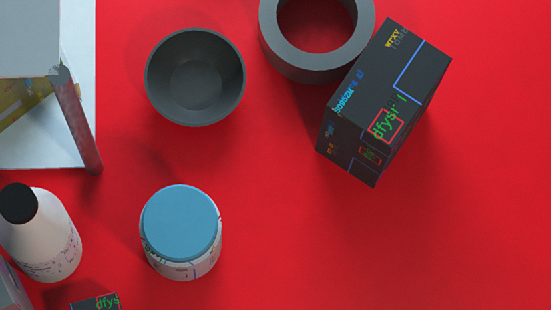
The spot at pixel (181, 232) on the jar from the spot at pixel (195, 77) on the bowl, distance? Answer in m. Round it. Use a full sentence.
Going straight from the spot at pixel (181, 232) on the jar to the spot at pixel (195, 77) on the bowl covers 0.2 meters.
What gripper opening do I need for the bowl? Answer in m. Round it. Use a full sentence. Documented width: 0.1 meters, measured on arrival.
The width across the bowl works out to 0.1 meters.
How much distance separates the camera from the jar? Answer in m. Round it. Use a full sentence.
The distance between the lens and the jar is 1.4 meters.
